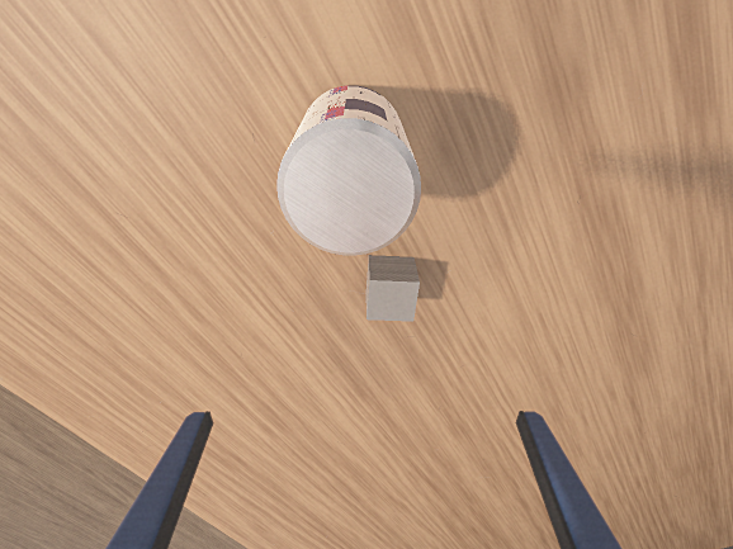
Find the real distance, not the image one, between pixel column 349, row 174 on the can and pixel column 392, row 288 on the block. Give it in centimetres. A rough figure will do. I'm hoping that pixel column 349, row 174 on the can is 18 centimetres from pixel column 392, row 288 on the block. About 14 centimetres.
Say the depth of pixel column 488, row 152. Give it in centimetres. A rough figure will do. About 31 centimetres.
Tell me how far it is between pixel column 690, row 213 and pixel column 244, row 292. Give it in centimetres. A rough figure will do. About 39 centimetres.
